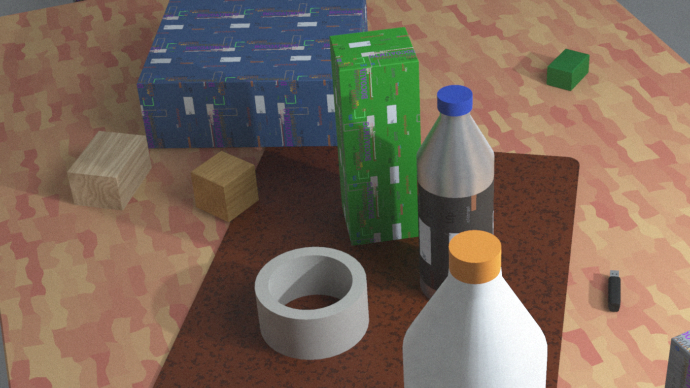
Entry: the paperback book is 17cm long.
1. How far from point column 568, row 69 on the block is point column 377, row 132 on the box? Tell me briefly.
The distance is about 37cm.
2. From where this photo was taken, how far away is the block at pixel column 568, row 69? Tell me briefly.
The camera is 140.2cm from the block at pixel column 568, row 69.
